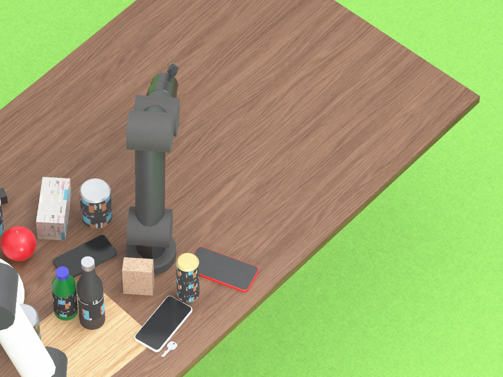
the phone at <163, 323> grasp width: 0.07 metres
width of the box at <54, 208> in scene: 0.07 metres
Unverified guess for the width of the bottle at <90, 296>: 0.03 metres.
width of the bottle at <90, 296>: 0.06 metres
